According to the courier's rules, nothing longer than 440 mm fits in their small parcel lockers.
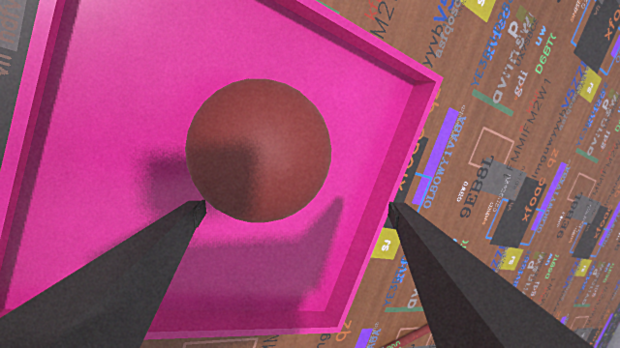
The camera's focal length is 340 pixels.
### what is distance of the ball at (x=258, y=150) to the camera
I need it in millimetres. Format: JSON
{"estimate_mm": 127}

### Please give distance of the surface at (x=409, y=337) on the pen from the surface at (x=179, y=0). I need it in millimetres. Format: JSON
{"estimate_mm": 324}

